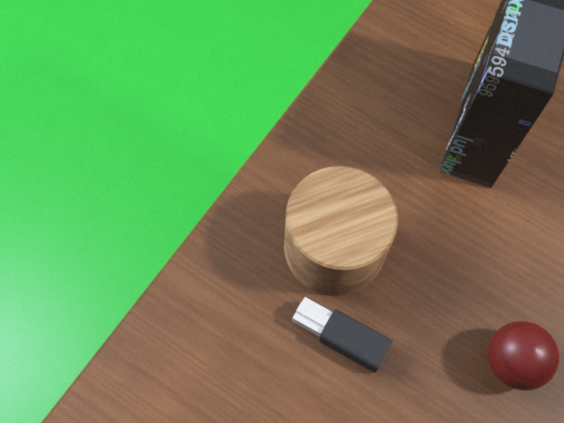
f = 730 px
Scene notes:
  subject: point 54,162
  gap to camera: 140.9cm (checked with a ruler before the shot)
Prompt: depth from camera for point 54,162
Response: The depth is 140.9cm.

